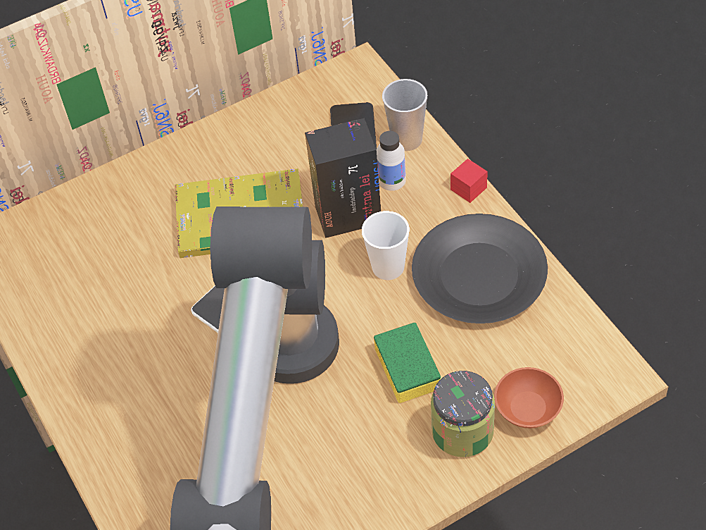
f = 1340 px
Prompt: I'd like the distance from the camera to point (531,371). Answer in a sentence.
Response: Point (531,371) has a depth from the camera of 1.86 meters.

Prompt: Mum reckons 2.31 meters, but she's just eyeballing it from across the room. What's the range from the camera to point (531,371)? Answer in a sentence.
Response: Along the camera's viewing axis, point (531,371) is 1.86 meters out.

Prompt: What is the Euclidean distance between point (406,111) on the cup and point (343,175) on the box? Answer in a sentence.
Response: A straight line from point (406,111) on the cup to point (343,175) on the box would be 0.18 meters long.

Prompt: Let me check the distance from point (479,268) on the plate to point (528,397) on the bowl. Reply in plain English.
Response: Straight-line distance, point (479,268) on the plate to point (528,397) on the bowl: 0.23 meters.

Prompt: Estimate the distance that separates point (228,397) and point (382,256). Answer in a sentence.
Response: In the real scene, point (228,397) and point (382,256) are separated by 0.4 meters, point to point.

